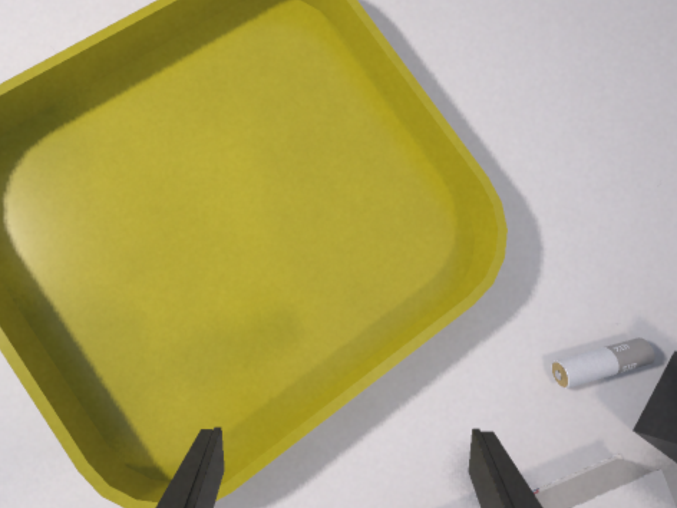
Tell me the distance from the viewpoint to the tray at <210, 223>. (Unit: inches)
approximately 10 in
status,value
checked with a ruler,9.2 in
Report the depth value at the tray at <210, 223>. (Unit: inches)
9.2 in
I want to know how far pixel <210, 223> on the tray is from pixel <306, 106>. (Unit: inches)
approximately 2.9 in
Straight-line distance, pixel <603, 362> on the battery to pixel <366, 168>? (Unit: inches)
approximately 5.6 in
